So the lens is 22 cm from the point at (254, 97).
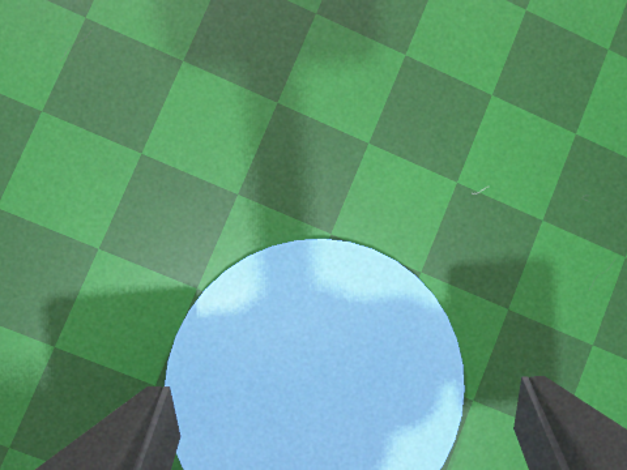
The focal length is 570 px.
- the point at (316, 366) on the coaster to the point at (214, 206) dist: 7.1 cm
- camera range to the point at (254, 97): 22 cm
